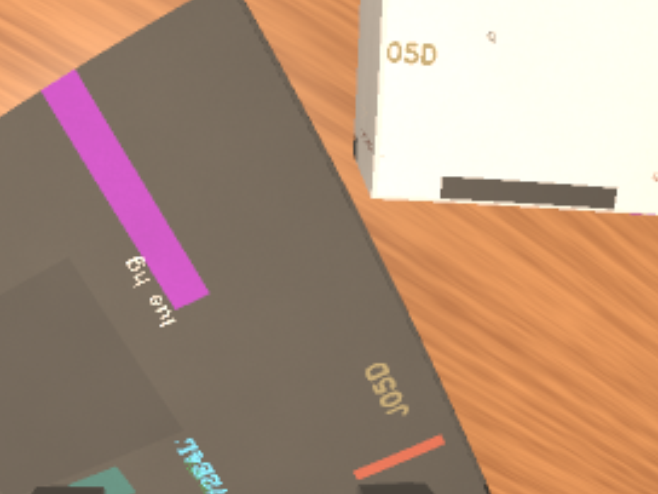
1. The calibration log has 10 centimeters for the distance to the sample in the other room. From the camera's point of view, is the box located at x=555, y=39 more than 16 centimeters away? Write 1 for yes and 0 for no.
0
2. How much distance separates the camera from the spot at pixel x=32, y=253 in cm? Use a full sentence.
The distance from the camera to the spot at pixel x=32, y=253 is 13.3 centimeters.
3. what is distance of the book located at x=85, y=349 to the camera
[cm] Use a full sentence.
The book located at x=85, y=349 sits 14.1 centimeters from the camera.
